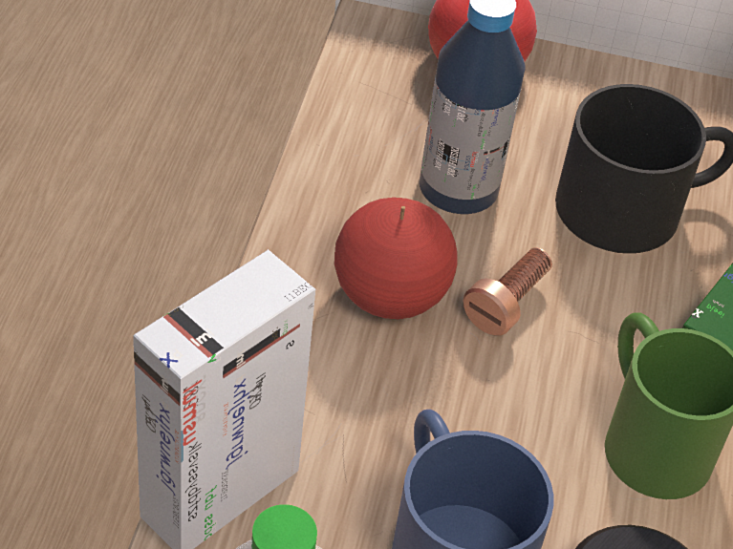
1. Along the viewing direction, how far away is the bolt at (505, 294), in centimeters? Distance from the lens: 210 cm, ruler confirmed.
210
